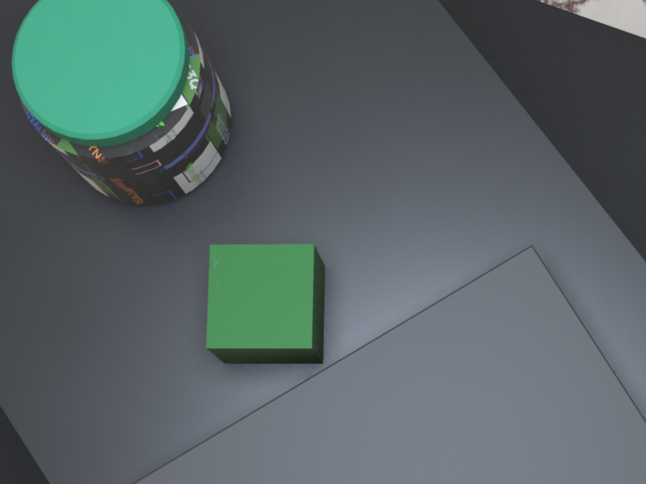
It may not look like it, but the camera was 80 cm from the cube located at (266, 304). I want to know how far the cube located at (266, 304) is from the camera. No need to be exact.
From what you told me, 80 cm.
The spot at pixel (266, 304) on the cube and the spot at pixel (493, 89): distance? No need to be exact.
20 cm
